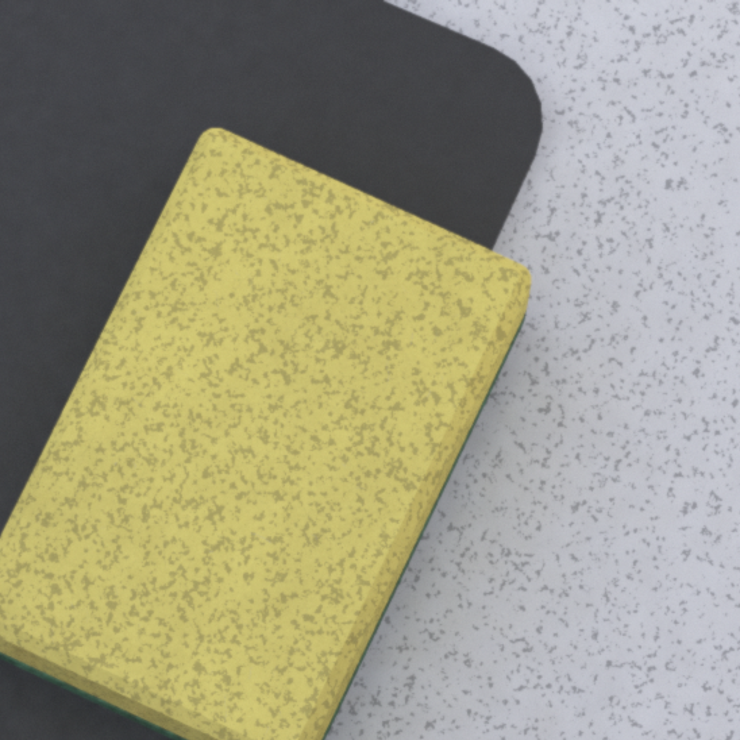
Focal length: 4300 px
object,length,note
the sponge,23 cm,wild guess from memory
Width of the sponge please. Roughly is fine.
6 cm

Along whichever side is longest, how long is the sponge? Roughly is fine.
9 cm

